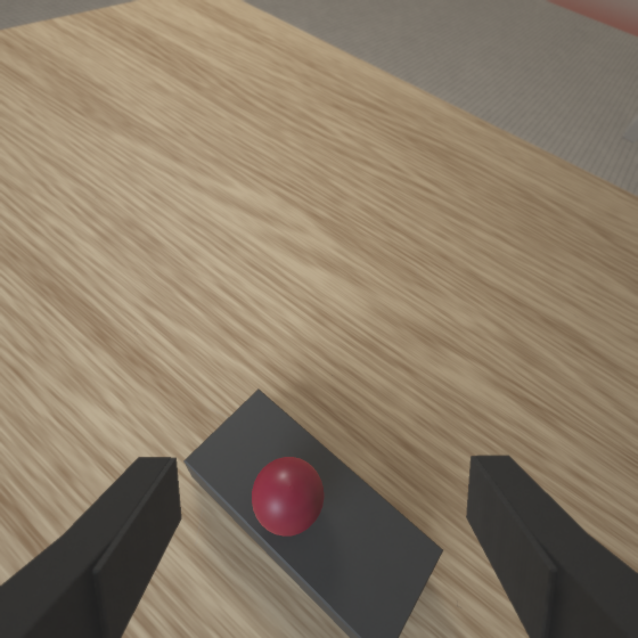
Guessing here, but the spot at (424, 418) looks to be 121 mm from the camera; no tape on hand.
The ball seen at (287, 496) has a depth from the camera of 144 mm.
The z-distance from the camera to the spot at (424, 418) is 238 mm.
